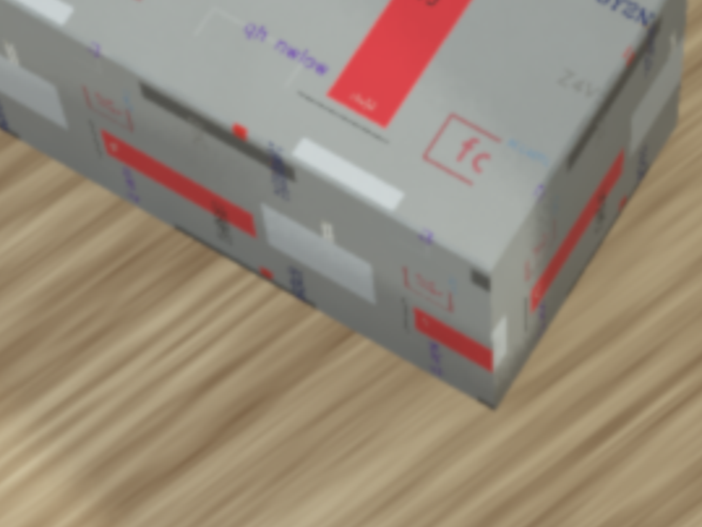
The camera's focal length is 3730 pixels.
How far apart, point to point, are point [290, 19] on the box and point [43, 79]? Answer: 2.2 inches
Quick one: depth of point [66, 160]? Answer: 27.7 inches
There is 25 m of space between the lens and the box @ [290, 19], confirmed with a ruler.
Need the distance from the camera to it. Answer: Roughly 25 inches. The 25 m figure must have the wrong number or unit.
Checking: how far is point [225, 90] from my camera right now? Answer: 24.8 inches
